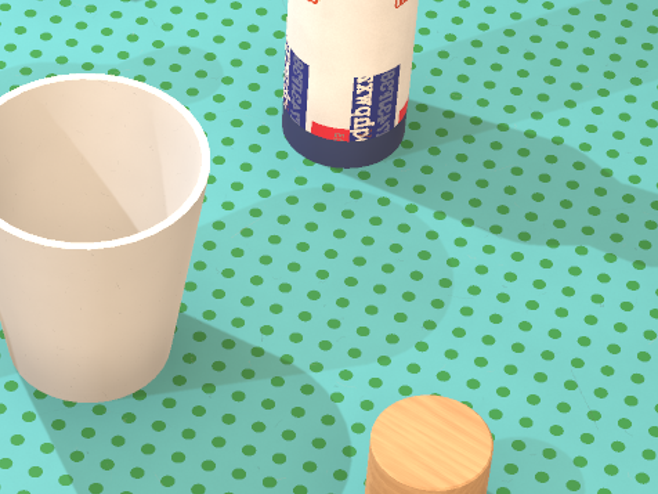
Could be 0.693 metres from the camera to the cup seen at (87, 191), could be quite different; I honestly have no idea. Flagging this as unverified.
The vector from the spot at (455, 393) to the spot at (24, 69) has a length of 0.239 metres.
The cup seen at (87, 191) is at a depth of 0.916 metres.
